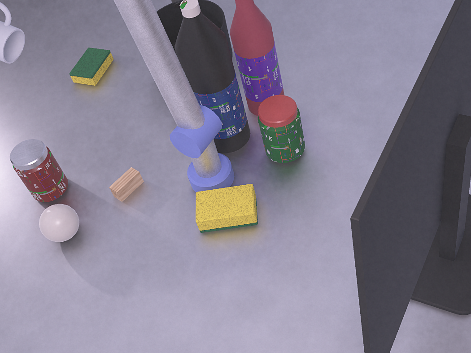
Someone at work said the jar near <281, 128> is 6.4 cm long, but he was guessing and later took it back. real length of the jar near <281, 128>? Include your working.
Depth ≈ 122.2 cm
Endpoints: (273, 95), (289, 161)
Span in the image = √((289 - 273)² + (161 - 95)²) = 68 px
Focal length ≈ 680 px
Actual span = depth × span in the image / focal length = 122.2 × 68 / 680 = 12.2 cm
